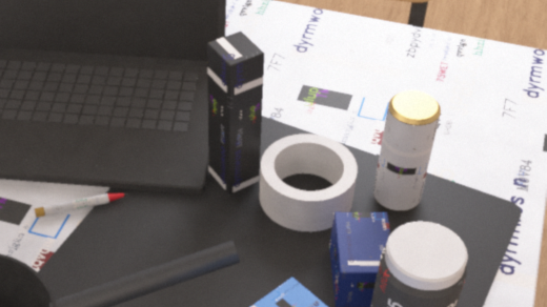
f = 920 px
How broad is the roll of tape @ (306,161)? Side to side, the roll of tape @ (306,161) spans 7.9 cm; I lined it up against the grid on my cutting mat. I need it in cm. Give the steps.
Actual size ≈ 7.9 cm (given)
So the width is 7.9 cm.
